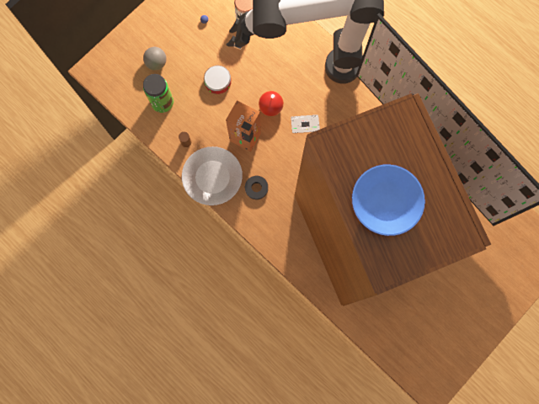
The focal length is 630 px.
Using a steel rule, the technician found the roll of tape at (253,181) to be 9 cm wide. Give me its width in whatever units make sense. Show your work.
Physical span = 9.0 cm, as given
No estimate is needed, so the answer is 9.0 cm.
